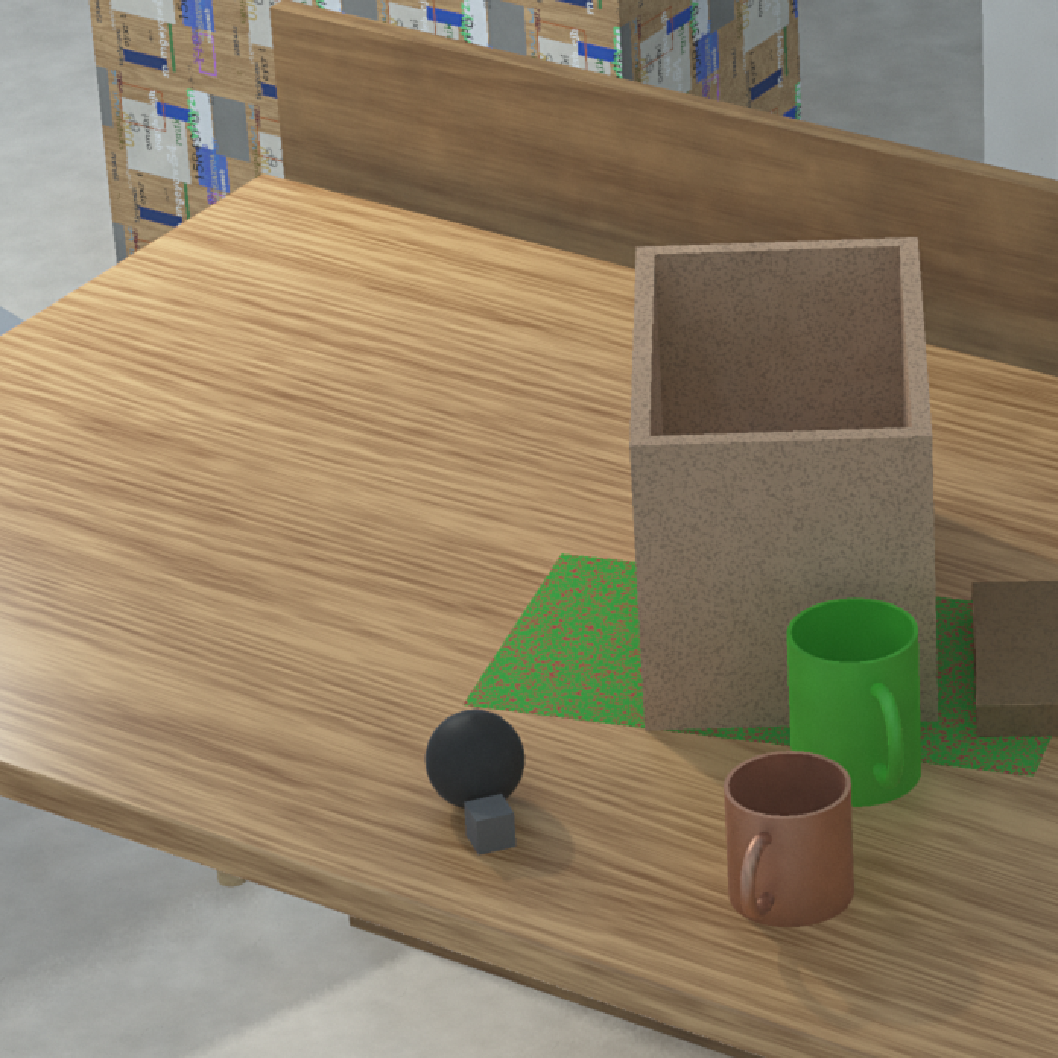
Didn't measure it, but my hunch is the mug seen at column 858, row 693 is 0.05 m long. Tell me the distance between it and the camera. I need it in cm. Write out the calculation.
Real span ~ 13.9 cm
Edges: (851, 599), (858, 805)
Span in pixels = sqrt((858 - 851)**2 + (805 - 599)**2) = 206 px
Focal length ~ 5200 px
Distance = focal length * real span / span in pixels = 5200 * 13.9 / 206 = 350.9 cm
